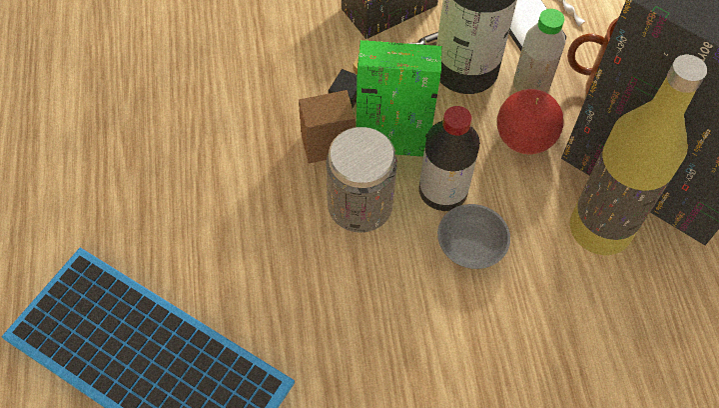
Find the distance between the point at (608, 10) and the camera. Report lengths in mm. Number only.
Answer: 1190
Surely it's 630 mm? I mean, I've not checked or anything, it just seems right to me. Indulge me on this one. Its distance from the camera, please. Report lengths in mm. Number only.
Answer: 1190
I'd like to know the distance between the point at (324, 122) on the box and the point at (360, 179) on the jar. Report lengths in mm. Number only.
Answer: 117
